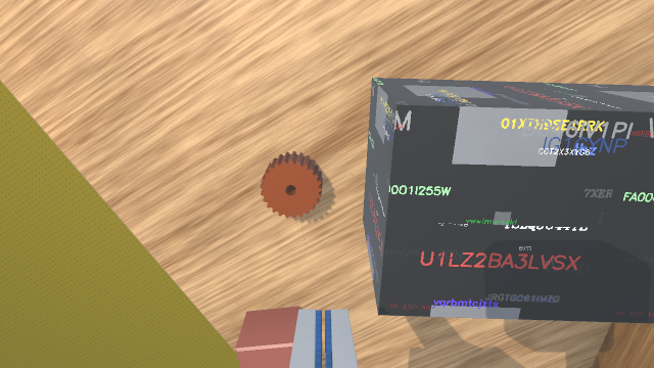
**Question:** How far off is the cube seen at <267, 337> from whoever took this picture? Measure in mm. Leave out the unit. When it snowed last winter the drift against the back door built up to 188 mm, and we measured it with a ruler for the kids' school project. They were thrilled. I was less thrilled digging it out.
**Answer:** 262

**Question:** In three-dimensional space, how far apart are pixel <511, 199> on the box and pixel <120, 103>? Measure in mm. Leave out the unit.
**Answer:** 222

